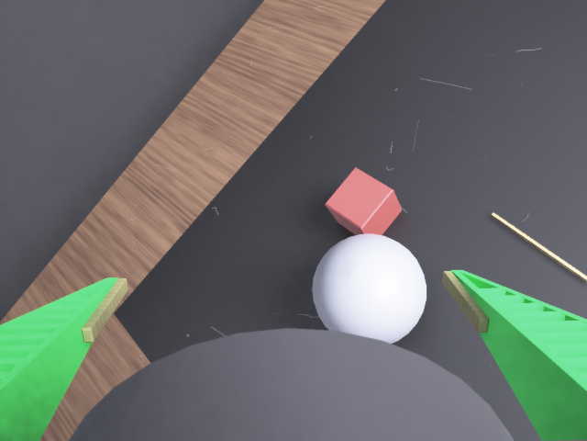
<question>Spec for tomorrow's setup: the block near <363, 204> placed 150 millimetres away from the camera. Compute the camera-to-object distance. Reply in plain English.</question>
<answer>Measured from the camera, the block near <363, 204> is 303 millimetres away.</answer>
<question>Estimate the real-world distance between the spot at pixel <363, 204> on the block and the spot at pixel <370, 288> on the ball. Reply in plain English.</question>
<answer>Measured in 3D, the distance from the spot at pixel <363, 204> on the block to the spot at pixel <370, 288> on the ball is 73 millimetres.</answer>
